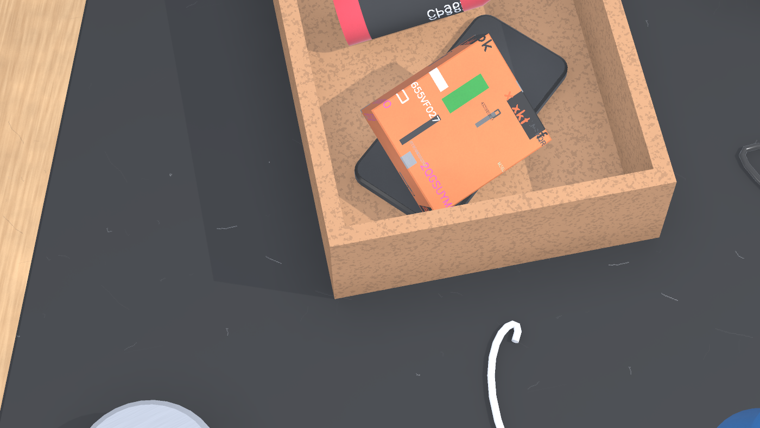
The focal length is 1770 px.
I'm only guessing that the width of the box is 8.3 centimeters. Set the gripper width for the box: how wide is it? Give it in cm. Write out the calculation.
Depth ≈ 104.3 cm
Opposite edges: (394, 165), (518, 84)
Apparent size = √((518 − 394)² + (165 − 84)²) = 148 px
Real size = depth × apparent size ÷ focal length = 104.3 × 148 ÷ 1770 = 8.7 cm
